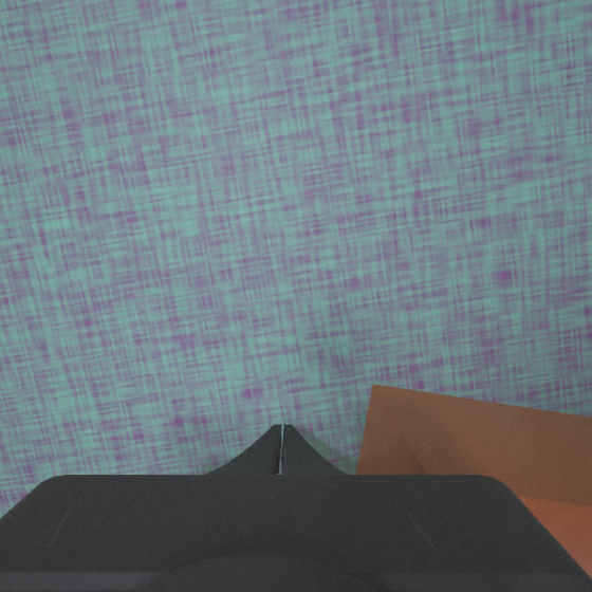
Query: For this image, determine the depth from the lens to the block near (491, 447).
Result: It's 5 inches away.
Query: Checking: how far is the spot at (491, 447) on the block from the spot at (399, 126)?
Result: That's roughly 5.8 inches.
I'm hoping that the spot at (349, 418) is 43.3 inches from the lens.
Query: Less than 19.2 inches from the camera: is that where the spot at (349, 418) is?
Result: yes
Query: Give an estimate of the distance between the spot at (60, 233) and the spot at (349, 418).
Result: It's about 7 inches.
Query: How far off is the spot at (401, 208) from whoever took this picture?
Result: Approximately 6.6 inches.
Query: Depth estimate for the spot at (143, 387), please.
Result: It's 7 inches away.
